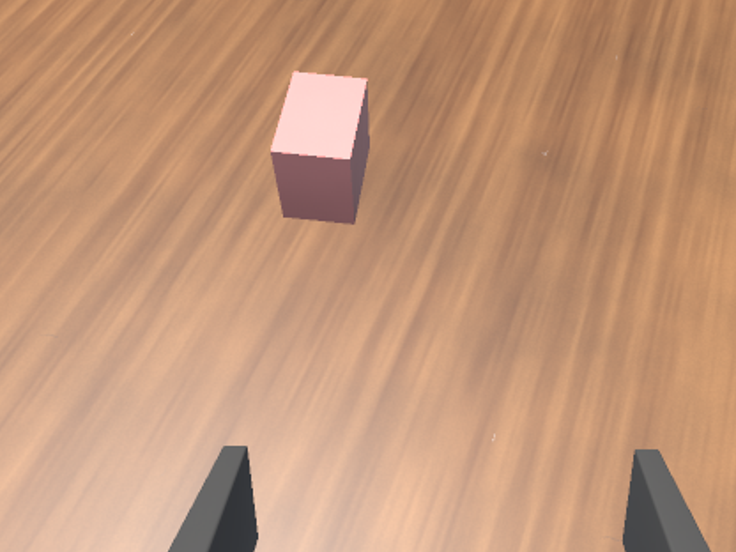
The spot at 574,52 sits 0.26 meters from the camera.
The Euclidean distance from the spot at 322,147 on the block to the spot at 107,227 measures 0.07 meters.
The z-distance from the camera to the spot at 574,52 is 0.26 meters.
